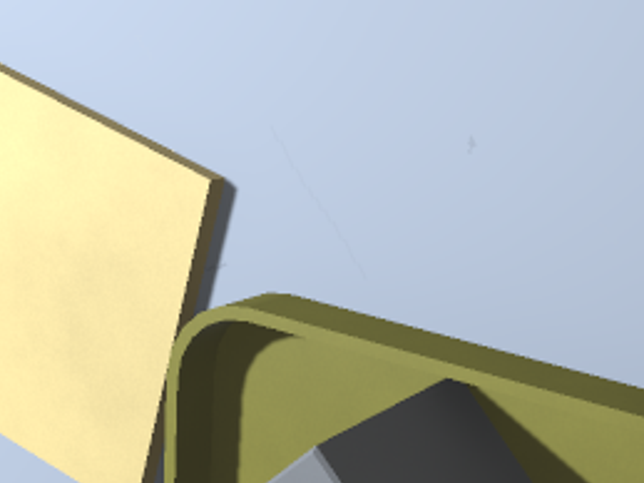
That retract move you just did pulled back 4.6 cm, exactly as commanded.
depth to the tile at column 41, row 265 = 27.5 cm
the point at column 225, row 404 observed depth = 25.3 cm
